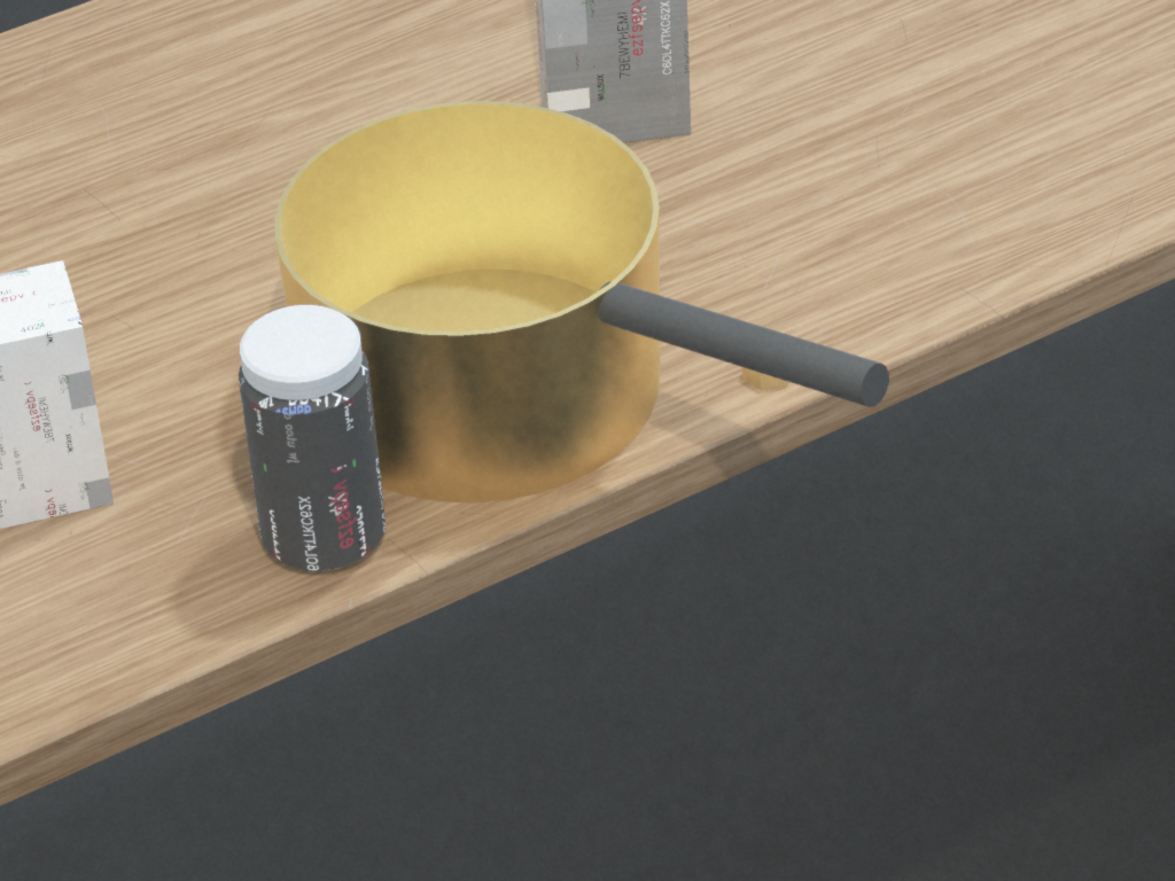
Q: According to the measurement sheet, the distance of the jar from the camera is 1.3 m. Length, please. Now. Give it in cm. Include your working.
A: Depth = 130.0 cm (given)
Edge pixels: (296, 305), (325, 569)
Span in pixels = √((325 − 296)² + (569 − 305)²) = 266 px
Focal length ≈ 3550 px
Actual span = depth × span in pixels ÷ focal length = 130.0 × 266 ÷ 3550 = 9.7 cm
